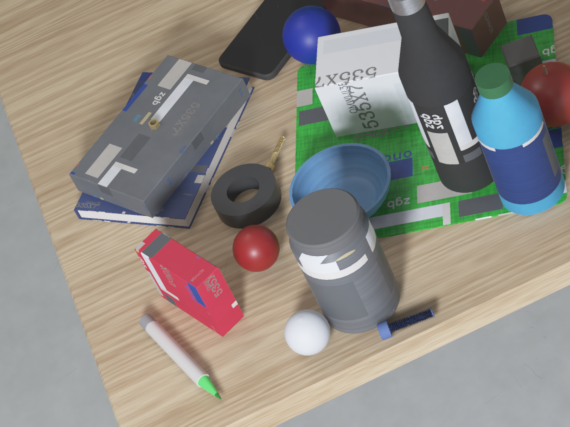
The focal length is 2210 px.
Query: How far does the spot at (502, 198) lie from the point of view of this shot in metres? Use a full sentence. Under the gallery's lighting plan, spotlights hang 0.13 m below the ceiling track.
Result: The spot at (502, 198) sits 1.95 m from the camera.
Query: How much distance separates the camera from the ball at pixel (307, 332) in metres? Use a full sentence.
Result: Seen from the camera, the ball at pixel (307, 332) lies at a depth of 1.9 m.
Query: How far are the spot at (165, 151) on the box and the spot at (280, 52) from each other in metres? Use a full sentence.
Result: Taking depth into account, the spot at (165, 151) on the box and the spot at (280, 52) are 0.17 m apart.
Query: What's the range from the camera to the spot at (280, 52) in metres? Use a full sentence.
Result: The camera is separated from the spot at (280, 52) by 2.17 m.
